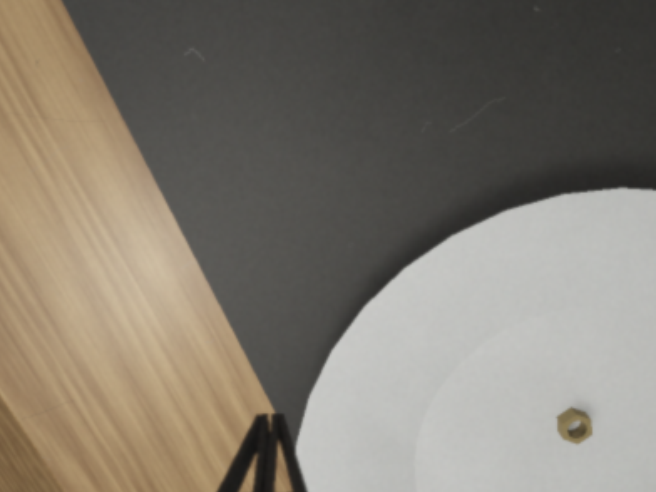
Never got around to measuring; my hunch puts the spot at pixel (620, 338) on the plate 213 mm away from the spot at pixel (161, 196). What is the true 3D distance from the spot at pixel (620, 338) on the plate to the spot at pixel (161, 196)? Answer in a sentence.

A straight line from the spot at pixel (620, 338) on the plate to the spot at pixel (161, 196) would be 201 mm long.

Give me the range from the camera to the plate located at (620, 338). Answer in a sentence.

The scene depth at the plate located at (620, 338) is 293 mm.

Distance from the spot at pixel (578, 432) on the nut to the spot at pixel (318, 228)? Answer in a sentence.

The Euclidean distance from the spot at pixel (578, 432) on the nut to the spot at pixel (318, 228) measures 146 mm.

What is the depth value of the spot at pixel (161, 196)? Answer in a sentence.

In camera coordinates, the spot at pixel (161, 196) has a depth of 273 mm.

